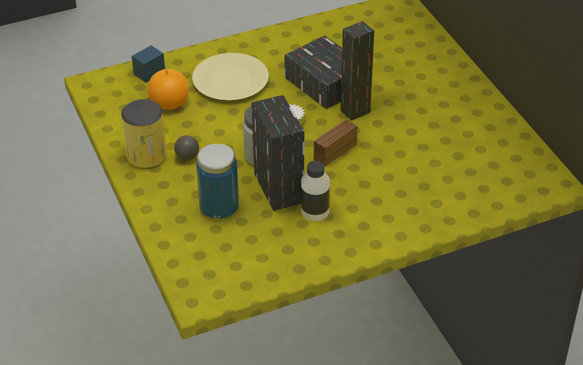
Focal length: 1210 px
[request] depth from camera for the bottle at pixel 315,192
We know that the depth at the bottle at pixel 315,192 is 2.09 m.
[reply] 2.09 m
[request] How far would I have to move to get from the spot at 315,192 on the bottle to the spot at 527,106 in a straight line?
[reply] 0.49 m
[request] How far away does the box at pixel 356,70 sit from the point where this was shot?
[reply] 2.26 m
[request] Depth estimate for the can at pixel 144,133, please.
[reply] 2.18 m
